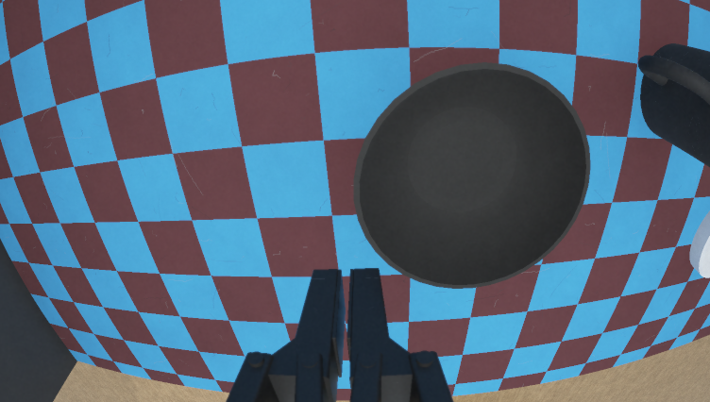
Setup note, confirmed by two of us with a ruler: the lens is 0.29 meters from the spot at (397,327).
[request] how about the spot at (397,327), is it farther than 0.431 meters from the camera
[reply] no
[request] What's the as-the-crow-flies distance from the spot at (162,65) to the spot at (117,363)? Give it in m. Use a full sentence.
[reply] The distance from the spot at (162,65) to the spot at (117,363) is 0.394 meters.
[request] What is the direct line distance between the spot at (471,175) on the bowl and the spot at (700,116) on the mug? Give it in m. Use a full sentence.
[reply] Measured in 3D, the distance from the spot at (471,175) on the bowl to the spot at (700,116) on the mug is 0.152 meters.
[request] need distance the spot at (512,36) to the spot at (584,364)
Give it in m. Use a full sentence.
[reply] The direct distance between the spot at (512,36) and the spot at (584,364) works out to 0.363 meters.
